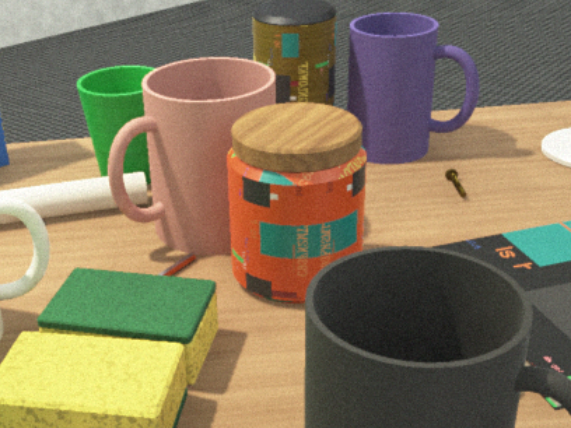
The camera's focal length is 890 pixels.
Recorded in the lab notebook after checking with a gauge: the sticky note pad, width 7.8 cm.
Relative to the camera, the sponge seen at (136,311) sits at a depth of 49 cm.
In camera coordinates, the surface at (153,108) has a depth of 58 cm.
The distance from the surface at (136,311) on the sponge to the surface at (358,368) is 19.2 cm.
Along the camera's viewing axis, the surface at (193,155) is 57.9 cm out.
